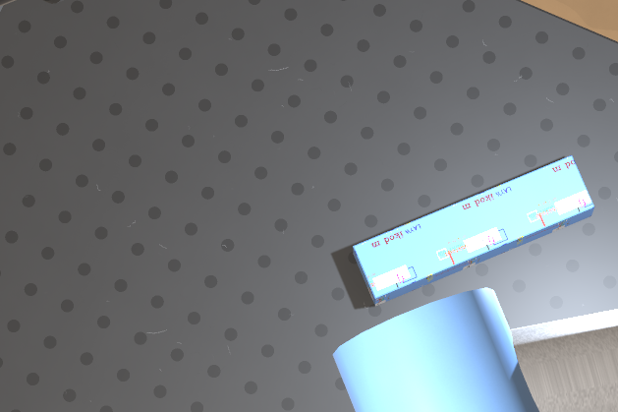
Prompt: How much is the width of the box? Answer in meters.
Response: 0.05

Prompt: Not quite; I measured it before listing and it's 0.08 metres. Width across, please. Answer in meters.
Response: 0.08

